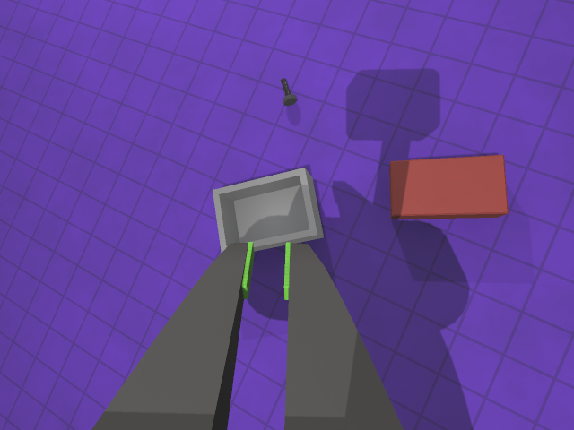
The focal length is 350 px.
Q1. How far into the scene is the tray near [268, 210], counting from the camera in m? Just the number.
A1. 0.356

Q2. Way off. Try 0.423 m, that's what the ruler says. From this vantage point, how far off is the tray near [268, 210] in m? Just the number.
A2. 0.423

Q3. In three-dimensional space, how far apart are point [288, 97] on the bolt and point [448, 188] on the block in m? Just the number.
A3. 0.209

